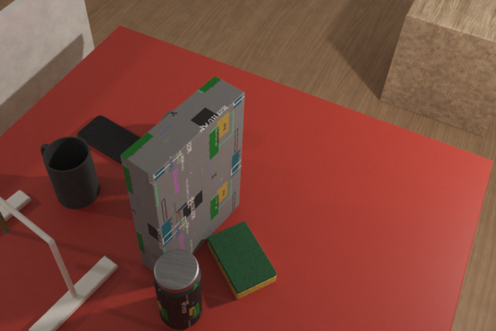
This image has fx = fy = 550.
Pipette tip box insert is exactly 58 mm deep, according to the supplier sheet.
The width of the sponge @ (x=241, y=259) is 77 mm.
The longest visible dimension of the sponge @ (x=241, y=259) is 116 mm.
